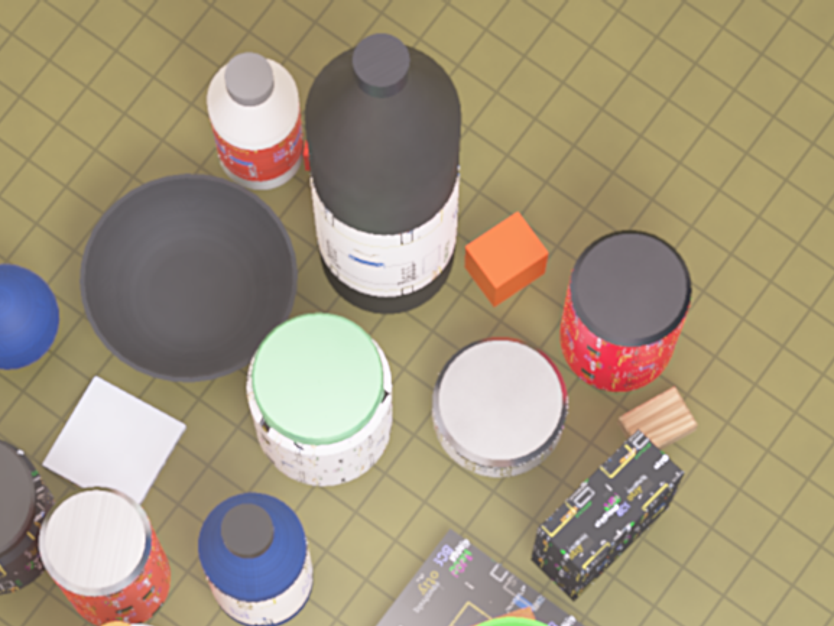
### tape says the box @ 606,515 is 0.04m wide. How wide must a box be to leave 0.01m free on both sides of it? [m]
0.06m

